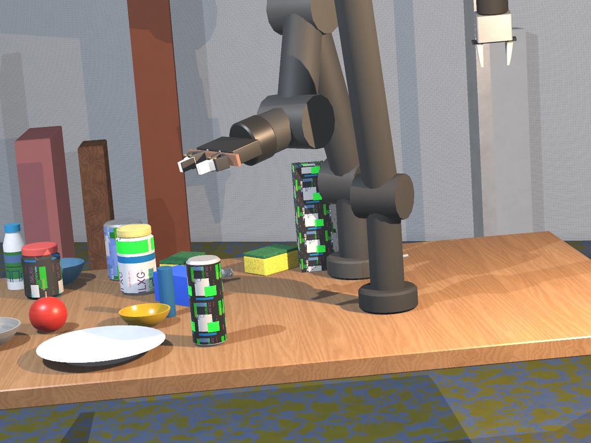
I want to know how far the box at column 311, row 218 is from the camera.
7.7ft.
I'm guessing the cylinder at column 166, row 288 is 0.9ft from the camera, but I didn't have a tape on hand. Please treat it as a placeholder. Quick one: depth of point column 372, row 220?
6.7ft.
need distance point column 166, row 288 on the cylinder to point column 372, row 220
1.2ft.
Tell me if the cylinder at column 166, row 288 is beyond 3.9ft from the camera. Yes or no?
Yes.
